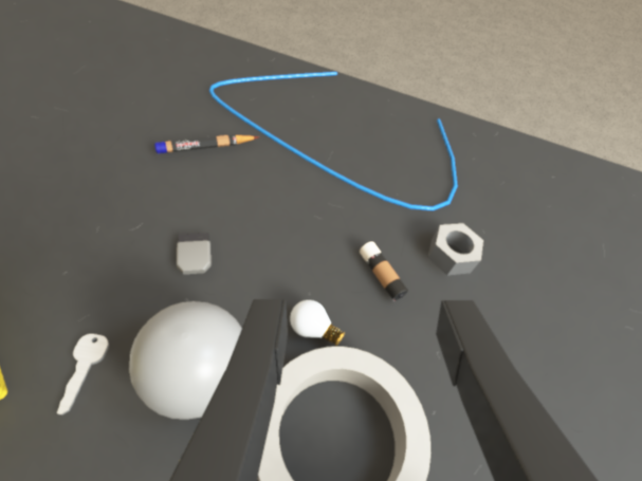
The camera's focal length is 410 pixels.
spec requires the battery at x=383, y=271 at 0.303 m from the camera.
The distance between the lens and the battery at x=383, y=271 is 0.325 m.
